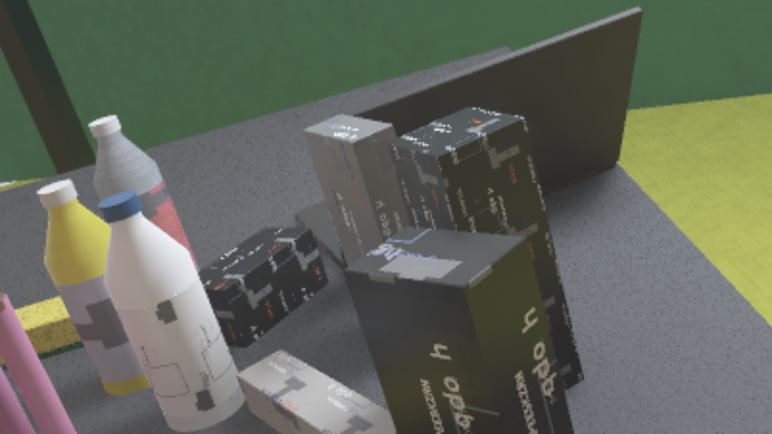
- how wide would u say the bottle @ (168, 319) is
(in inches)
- About 2.7 inches.
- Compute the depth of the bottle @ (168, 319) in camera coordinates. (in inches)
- I'd estimate 30.5 inches.
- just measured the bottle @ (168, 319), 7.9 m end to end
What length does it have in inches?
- It looks closer to 7.9 inches, so I'd double-check that 7.9 m.
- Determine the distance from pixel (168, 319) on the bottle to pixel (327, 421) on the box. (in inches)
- Around 6.6 inches, point to point.
